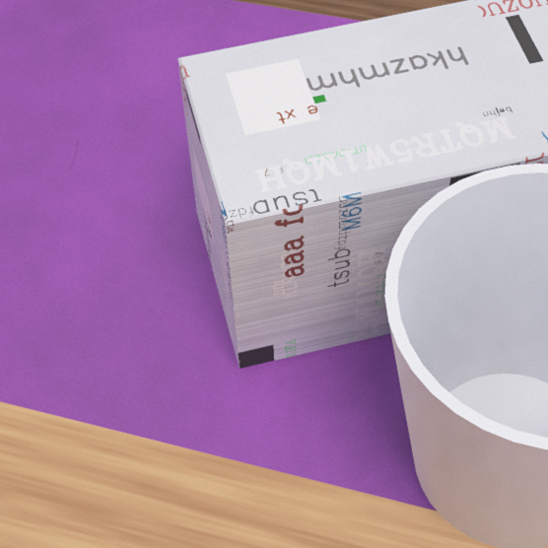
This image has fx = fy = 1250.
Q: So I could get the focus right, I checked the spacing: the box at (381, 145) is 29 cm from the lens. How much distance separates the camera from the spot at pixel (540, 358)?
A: About 31.7 cm.
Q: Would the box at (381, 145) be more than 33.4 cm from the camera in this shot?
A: Nope.
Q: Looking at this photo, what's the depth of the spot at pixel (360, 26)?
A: About 31.2 cm.
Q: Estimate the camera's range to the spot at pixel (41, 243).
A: About 35.7 cm.
